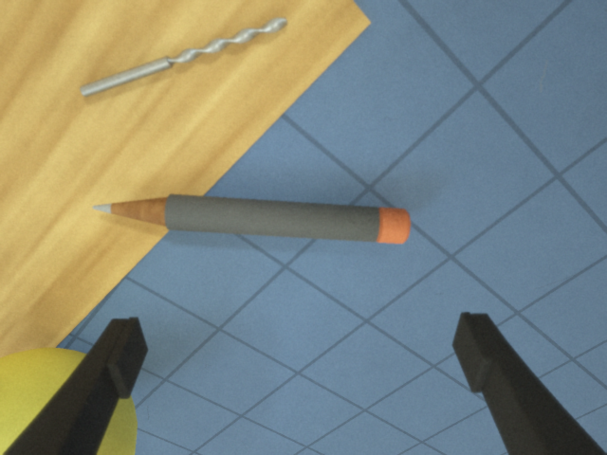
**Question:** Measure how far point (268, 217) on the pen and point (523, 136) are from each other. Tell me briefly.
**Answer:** It comes to 7.8 centimetres.

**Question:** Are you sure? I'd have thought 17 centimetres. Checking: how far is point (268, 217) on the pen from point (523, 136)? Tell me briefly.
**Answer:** roughly 7.8 centimetres

